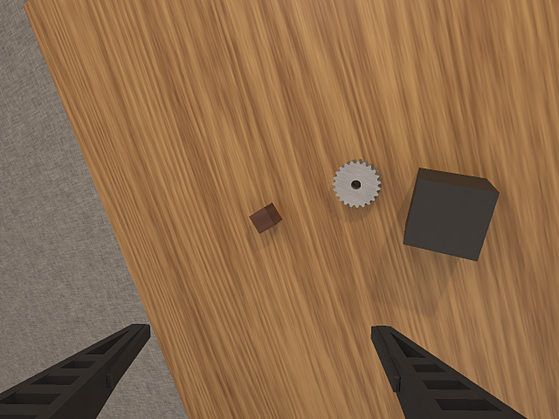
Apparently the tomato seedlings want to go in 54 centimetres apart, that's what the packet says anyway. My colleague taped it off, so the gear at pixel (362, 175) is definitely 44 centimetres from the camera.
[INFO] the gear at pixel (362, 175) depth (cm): 44
